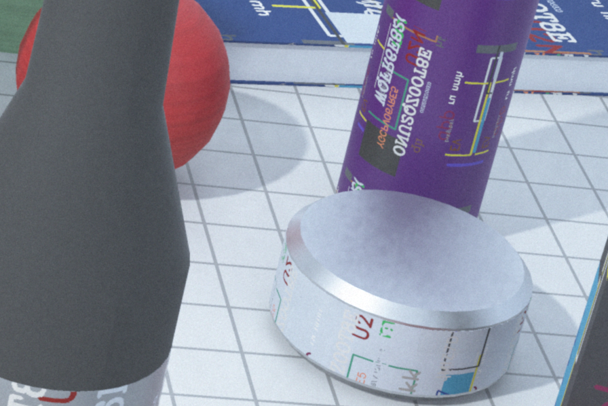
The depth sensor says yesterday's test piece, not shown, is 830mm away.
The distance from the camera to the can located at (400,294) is 823mm.
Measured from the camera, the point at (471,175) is 915mm away.
